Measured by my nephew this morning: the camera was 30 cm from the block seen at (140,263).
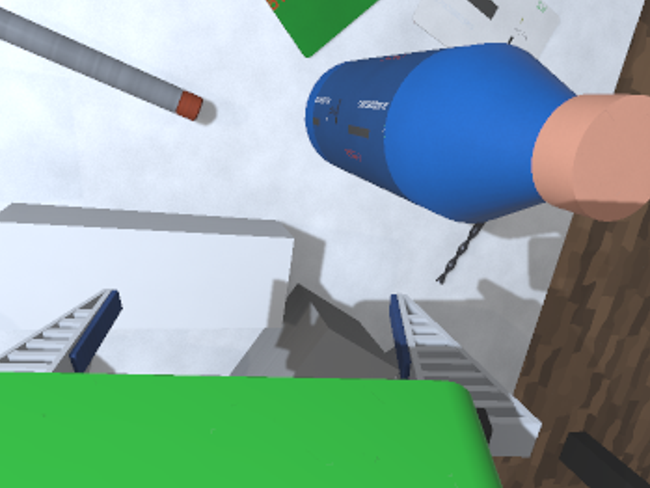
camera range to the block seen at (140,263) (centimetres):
30
